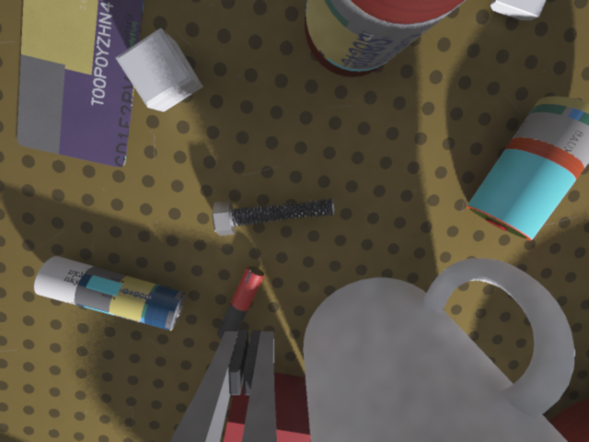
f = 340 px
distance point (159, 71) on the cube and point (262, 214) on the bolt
about 0.079 m

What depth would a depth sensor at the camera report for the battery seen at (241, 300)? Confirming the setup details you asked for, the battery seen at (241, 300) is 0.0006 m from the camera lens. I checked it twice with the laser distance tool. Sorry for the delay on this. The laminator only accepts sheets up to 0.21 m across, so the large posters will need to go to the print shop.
Roughly 0.185 m. The 0.0006 m figure must have the wrong number or unit.

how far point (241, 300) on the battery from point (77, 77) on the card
about 0.139 m

